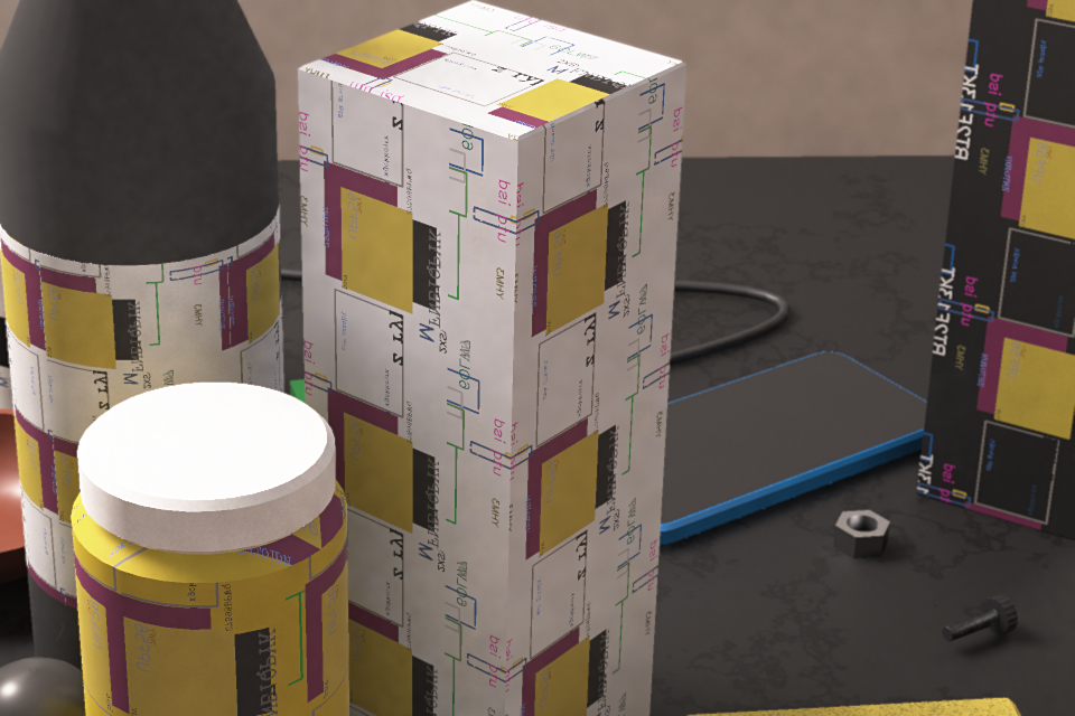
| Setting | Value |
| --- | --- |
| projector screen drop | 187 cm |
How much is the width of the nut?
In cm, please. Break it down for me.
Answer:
Distance ≈ 79.3 cm
Edge pixels: (836, 531), (887, 536)
Span in the image = √((887 - 836)² + (536 - 531)²) = 51 px
Focal length ≈ 2430 px
Physical span = distance · span in the image / focal length = 79.3 · 51 / 2430 = 1.7 cm
